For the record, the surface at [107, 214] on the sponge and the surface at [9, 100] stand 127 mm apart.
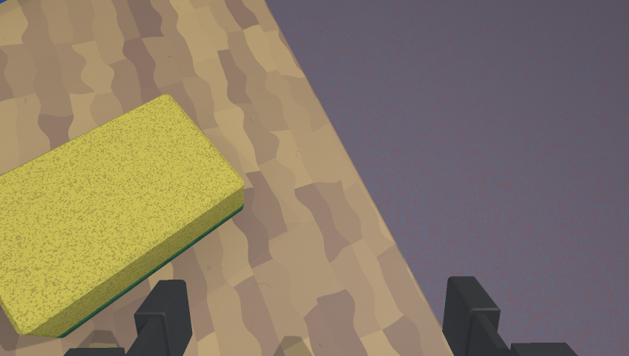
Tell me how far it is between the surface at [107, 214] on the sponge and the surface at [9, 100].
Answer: 127 mm.
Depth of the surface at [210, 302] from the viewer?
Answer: 196 mm.
